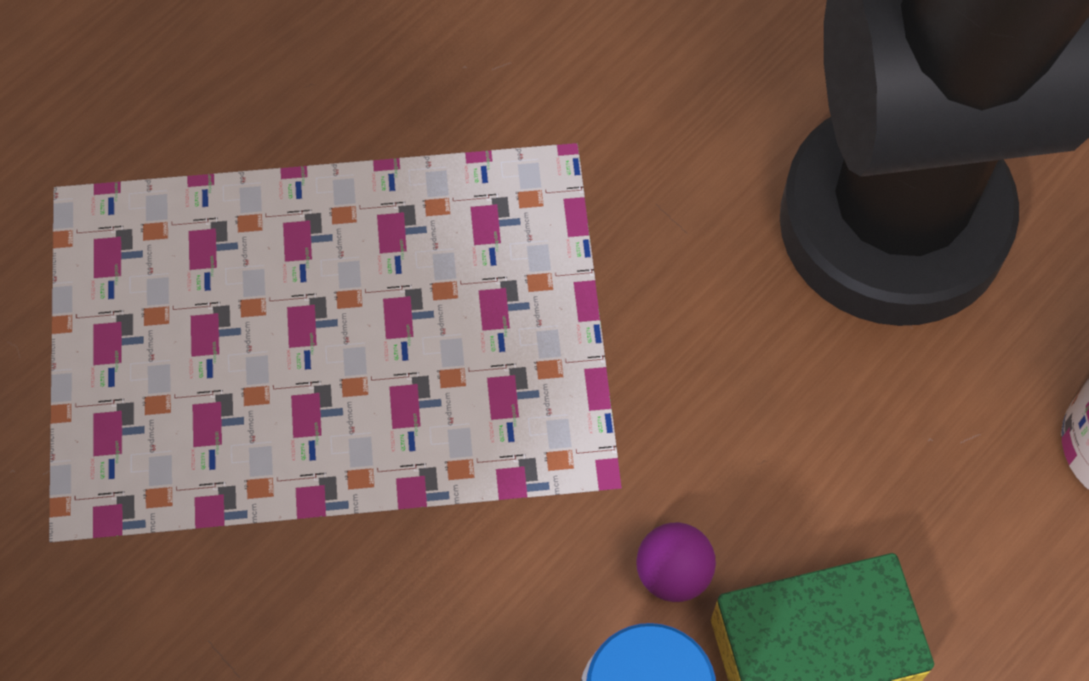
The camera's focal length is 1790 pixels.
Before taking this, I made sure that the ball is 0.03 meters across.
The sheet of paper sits 0.75 meters from the camera.
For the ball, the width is 0.03 meters.
